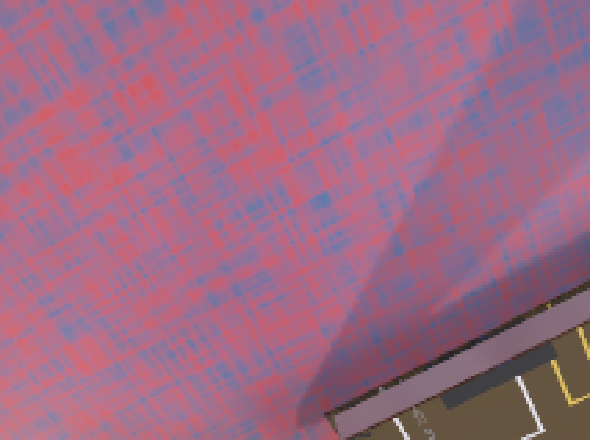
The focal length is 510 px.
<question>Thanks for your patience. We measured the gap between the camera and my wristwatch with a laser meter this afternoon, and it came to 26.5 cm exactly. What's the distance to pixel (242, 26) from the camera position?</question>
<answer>~10.7 cm</answer>
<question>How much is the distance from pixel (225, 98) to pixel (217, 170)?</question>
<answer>~1.5 cm</answer>
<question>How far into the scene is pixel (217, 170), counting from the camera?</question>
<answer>~11.4 cm</answer>
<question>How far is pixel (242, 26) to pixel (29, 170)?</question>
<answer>~5.4 cm</answer>
